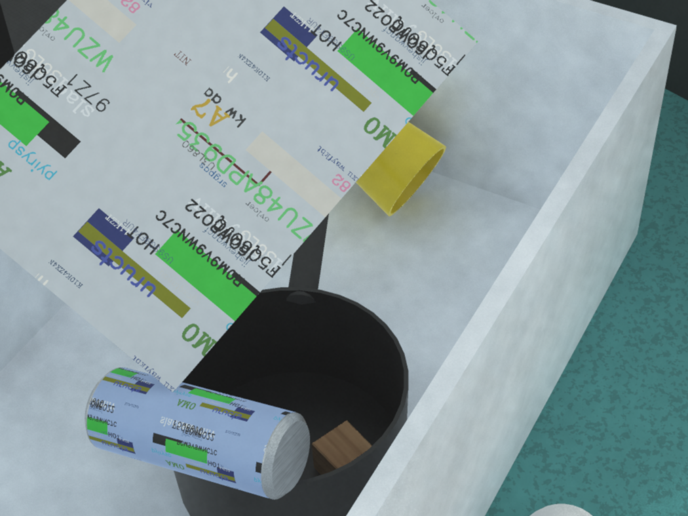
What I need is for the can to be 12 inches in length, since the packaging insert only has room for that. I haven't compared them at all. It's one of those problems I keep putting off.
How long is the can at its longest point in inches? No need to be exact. 6
